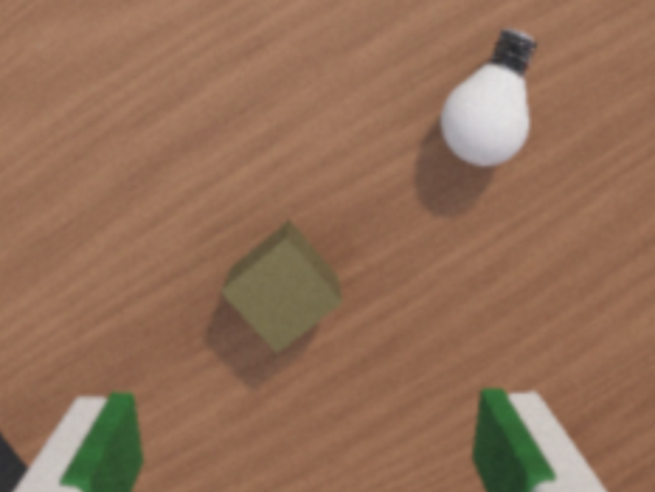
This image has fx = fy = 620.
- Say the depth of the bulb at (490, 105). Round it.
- 22 centimetres.
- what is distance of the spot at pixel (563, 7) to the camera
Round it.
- 24 centimetres.
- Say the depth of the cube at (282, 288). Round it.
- 23 centimetres.
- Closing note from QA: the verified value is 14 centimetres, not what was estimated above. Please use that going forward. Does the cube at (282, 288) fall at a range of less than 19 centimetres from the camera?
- Yes.
